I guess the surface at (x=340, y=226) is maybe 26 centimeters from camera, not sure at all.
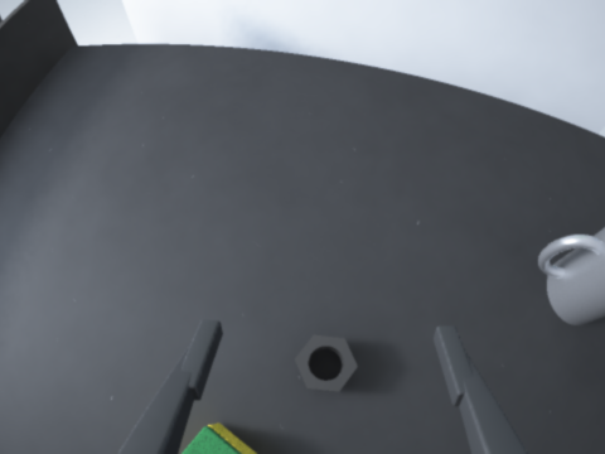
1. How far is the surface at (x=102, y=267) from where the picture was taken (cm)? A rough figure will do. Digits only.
30
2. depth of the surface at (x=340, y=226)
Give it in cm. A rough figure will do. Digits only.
31
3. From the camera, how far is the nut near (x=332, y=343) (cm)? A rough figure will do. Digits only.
24
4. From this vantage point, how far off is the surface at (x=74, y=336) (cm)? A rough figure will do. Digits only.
27
